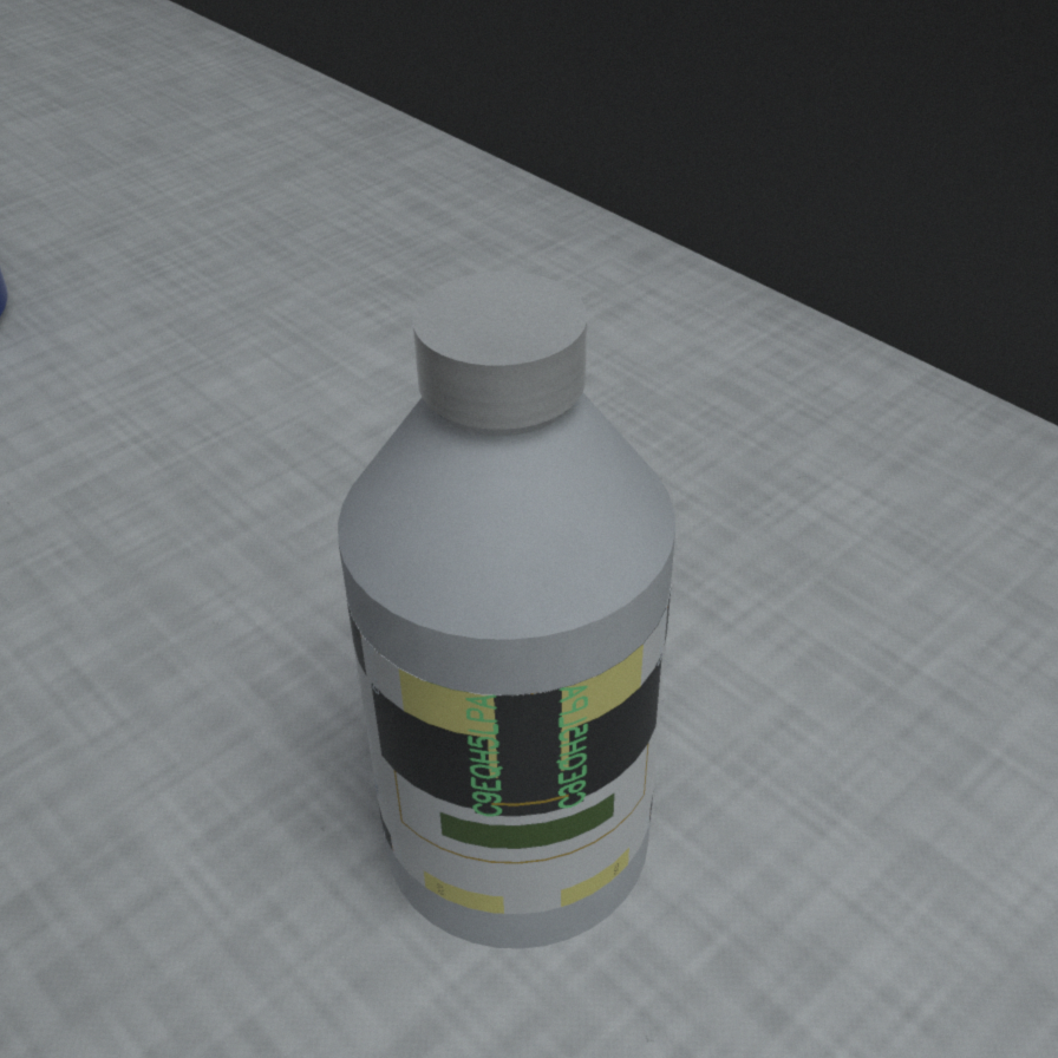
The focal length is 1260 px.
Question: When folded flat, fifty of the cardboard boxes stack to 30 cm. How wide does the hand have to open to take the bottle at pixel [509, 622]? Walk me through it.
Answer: Distance ≈ 24.4 cm
Edges: (352, 632), (670, 586)
Apparent size = √((670 - 352)² + (632 - 586)²) = 321 px
Physical size = distance × apparent size / focal length = 24.4 × 321 / 1260 = 6.2 cm
